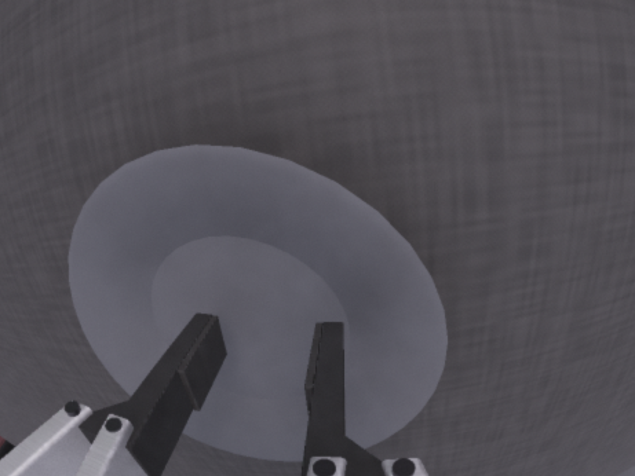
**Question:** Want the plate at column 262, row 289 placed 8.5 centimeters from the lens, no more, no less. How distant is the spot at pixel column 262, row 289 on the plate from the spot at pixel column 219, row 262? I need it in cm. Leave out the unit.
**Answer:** 1.8

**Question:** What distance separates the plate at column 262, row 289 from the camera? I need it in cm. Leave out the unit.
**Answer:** 11.5

